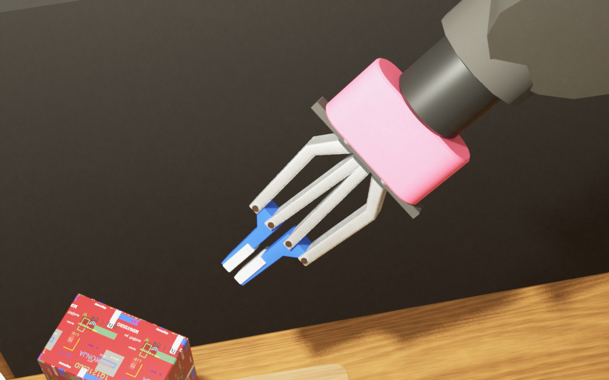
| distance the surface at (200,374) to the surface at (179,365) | 158 millimetres |
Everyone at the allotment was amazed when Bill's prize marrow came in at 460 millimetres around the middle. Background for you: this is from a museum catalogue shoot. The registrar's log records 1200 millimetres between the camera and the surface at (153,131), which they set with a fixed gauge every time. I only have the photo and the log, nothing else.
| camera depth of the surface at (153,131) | 1200 millimetres |
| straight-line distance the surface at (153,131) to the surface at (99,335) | 413 millimetres |
